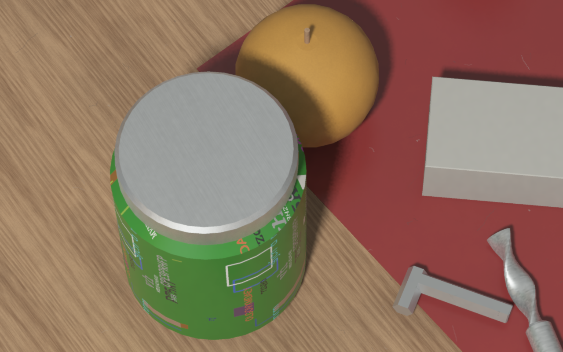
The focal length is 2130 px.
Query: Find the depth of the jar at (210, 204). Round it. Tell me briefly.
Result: Close to 0.89 meters.
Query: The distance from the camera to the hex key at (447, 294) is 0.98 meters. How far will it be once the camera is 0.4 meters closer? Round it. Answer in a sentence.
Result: It works out to 0.58 meters.
